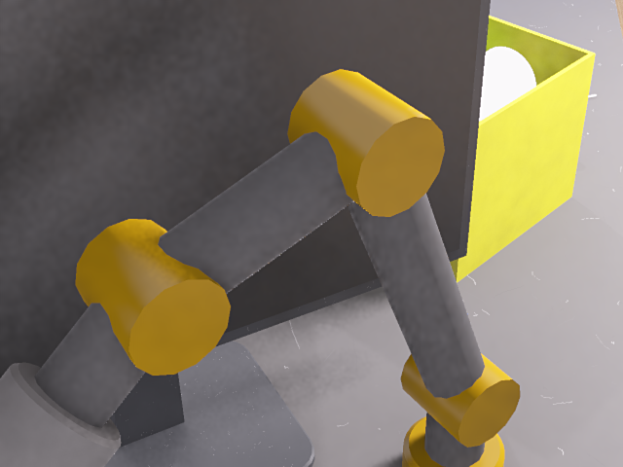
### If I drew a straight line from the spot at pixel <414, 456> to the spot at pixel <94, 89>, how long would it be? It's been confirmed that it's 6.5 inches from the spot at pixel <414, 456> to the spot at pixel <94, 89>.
6.5 inches

